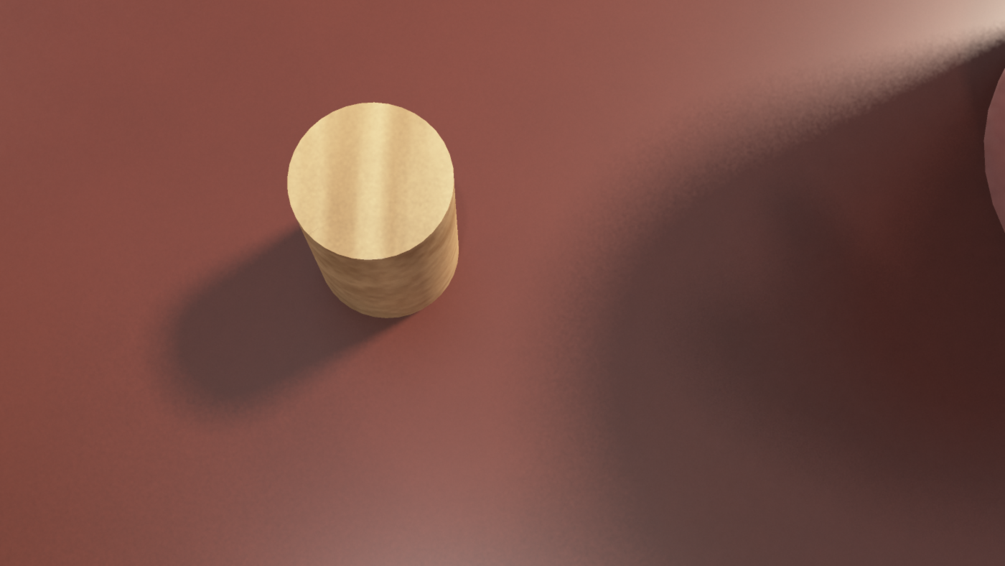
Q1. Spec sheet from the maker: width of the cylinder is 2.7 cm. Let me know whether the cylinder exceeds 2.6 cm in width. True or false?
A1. True.

